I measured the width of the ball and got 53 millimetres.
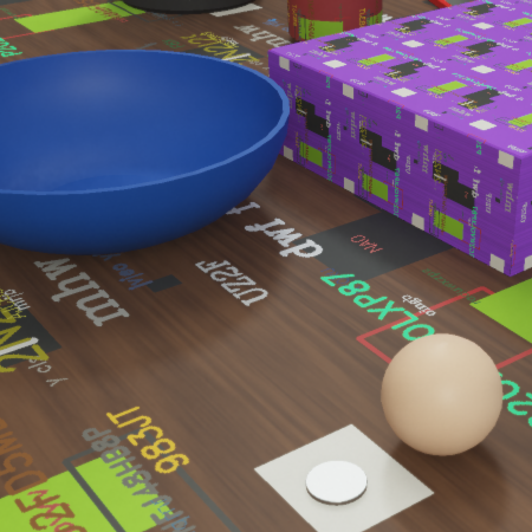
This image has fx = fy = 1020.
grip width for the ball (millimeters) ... 53
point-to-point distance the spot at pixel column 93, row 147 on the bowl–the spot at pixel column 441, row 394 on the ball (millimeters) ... 411
